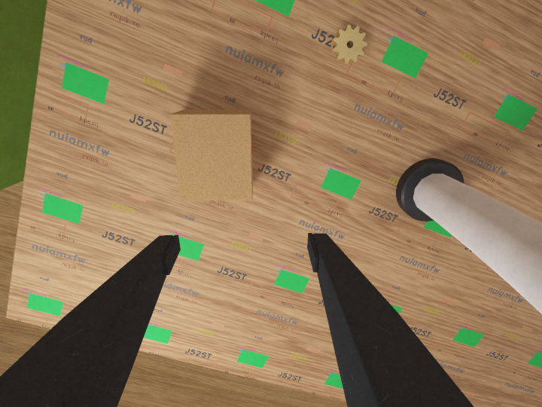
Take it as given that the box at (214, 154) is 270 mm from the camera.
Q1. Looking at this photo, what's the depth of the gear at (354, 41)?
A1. 281 mm

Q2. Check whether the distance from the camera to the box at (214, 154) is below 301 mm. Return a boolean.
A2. True

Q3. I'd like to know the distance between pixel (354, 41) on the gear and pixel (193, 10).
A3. 149 mm

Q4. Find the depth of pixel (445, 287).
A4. 399 mm

